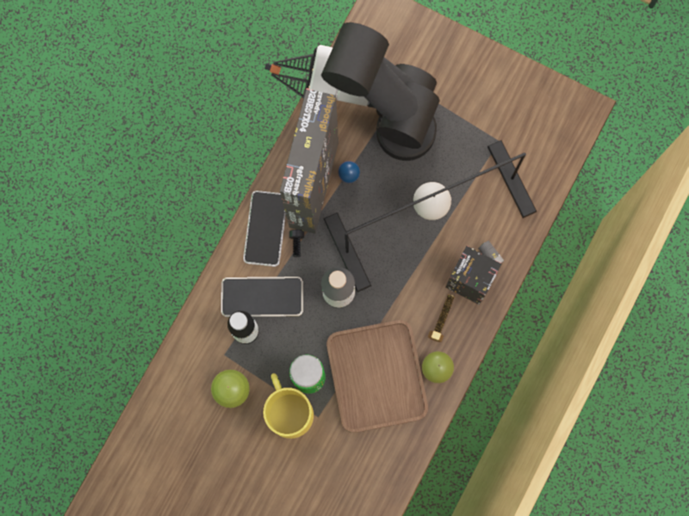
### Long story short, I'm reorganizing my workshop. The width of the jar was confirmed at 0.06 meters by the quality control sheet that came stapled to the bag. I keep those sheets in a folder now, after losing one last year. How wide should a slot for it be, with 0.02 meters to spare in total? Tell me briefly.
That comes to 0.08 meters.

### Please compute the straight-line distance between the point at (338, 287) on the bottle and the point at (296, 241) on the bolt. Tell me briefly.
0.19 meters

